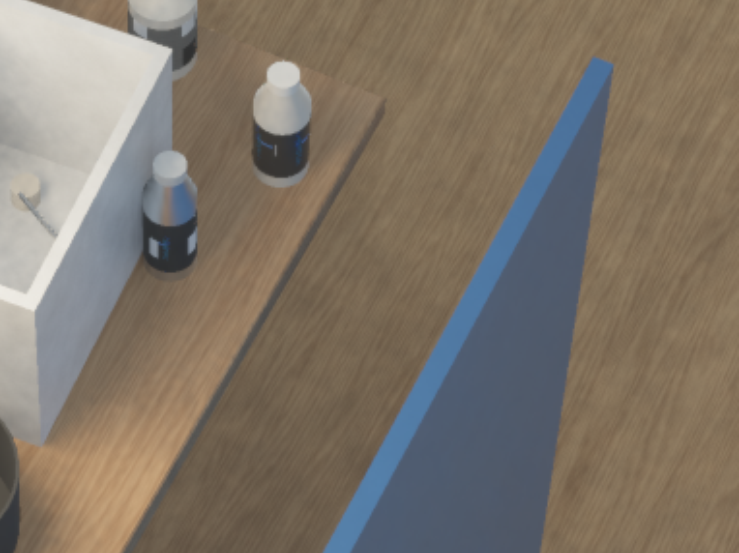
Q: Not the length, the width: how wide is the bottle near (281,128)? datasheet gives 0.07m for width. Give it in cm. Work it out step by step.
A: True size ≈ 7.0 cm (your figure)
So the width is 7.0 cm.
